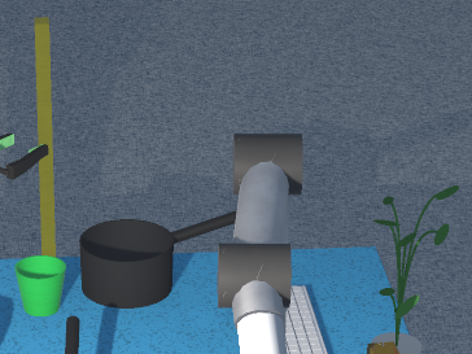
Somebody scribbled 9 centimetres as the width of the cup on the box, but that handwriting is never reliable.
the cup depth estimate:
327 centimetres
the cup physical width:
8 centimetres
